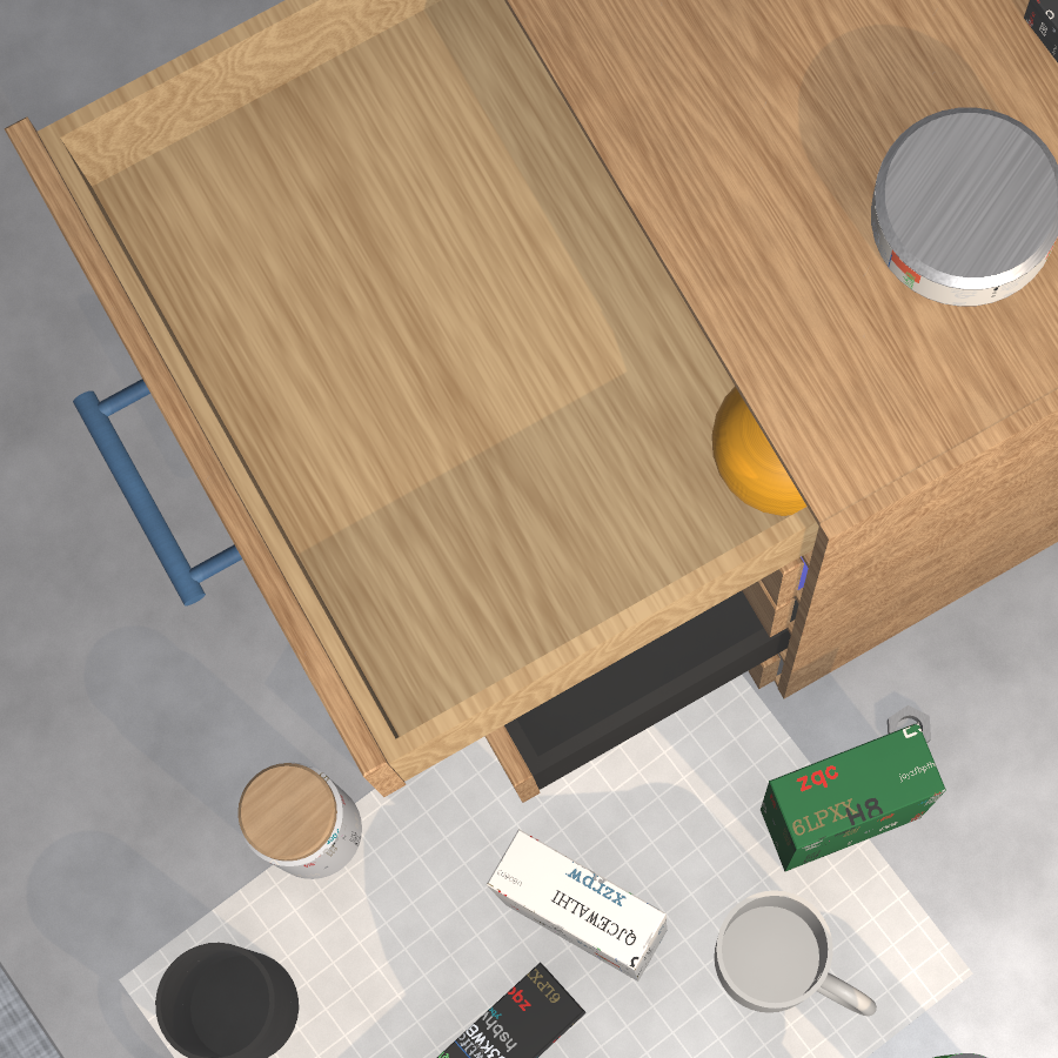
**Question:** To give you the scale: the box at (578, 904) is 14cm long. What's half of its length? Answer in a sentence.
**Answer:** Going by the figure you gave, it's 7cm.

